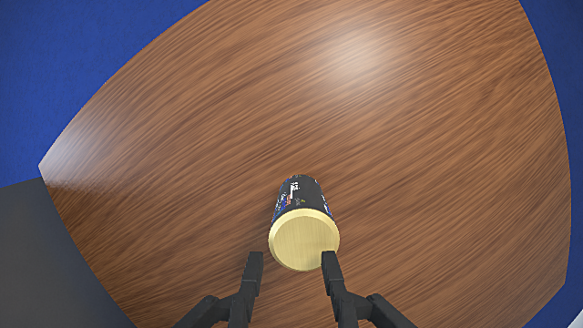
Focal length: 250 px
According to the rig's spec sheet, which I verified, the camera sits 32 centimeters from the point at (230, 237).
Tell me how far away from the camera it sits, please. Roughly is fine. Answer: 32 centimeters
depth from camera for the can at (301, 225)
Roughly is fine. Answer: roughly 17 centimeters
